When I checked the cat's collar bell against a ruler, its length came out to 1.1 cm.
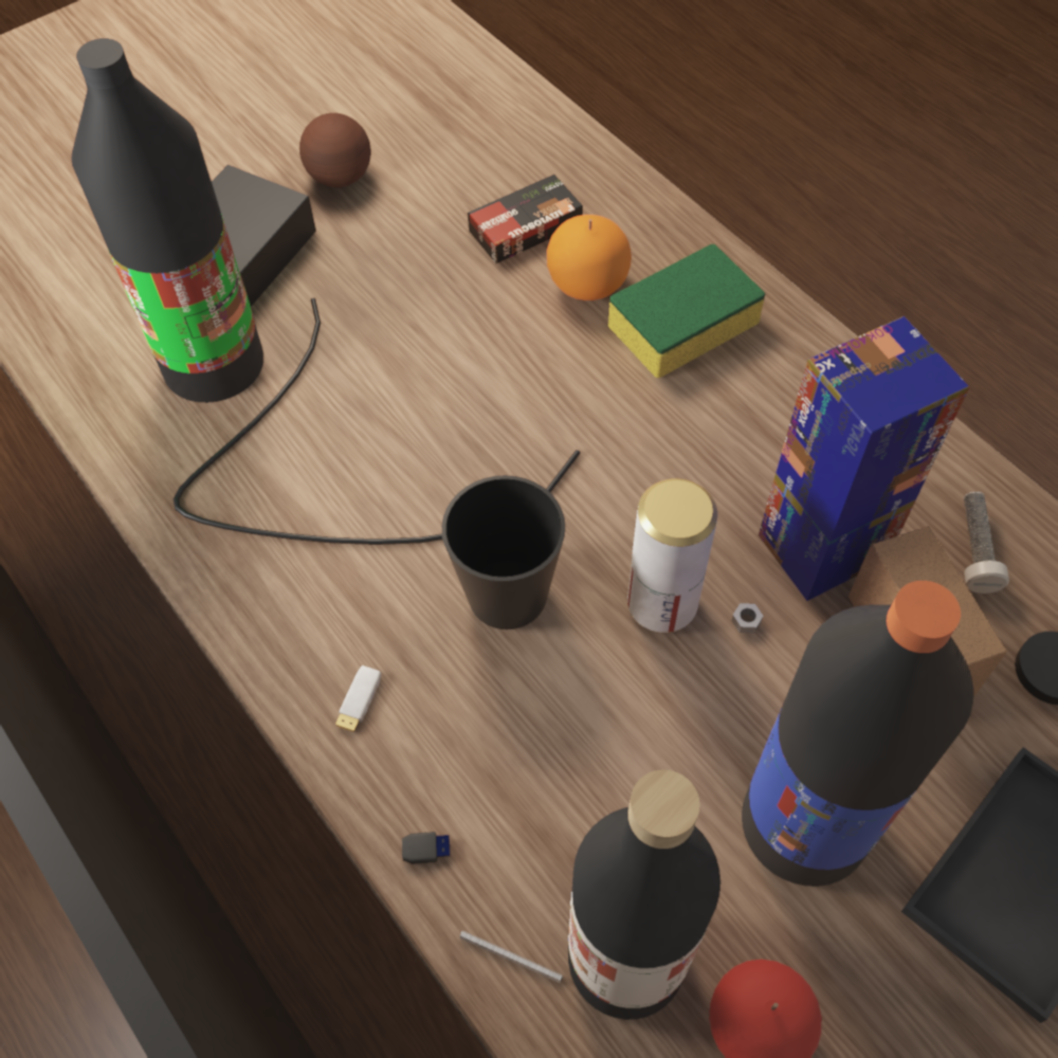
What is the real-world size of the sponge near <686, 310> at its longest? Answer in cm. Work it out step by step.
Depth ~ 103.6 cm
Opposite edges: (625, 342), (747, 275)
Span in pixels = sqrt((747 - 625)**2 + (342 - 275)**2) = 139 px
Focal length ~ 1220 px
True span = depth * span in pixels / focal length = 103.6 * 139 / 1220 = 11.8 cm
